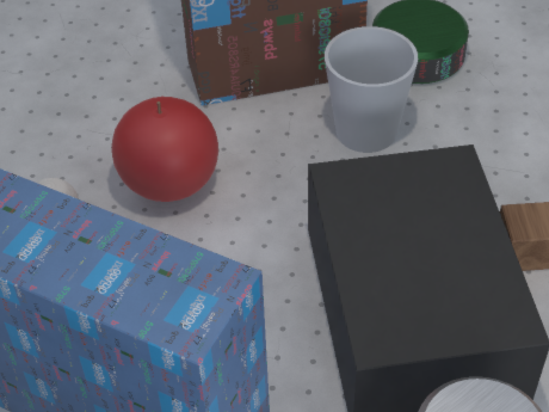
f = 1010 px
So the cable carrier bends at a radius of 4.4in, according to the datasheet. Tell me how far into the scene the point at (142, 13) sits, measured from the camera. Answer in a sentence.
The point at (142, 13) sits about 38.3in away.
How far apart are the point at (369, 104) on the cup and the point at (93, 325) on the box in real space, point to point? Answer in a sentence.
I get 13.4in.
